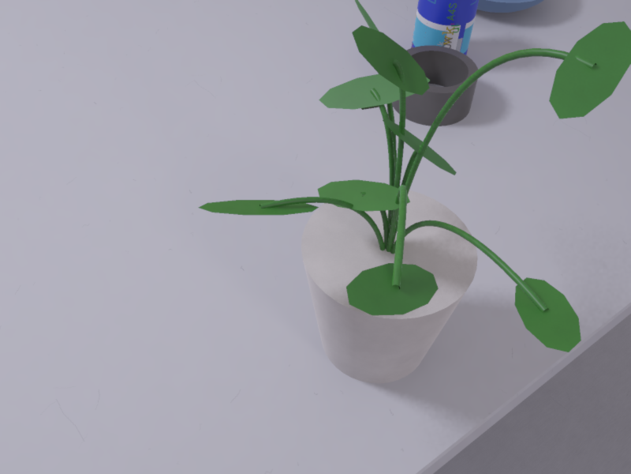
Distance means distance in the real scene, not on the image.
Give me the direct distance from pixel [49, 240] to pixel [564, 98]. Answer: 20.9 inches
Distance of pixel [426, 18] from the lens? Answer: 33.6 inches
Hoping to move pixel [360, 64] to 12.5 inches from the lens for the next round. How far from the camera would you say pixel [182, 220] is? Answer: 27.7 inches
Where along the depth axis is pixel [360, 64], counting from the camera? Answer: 35.6 inches
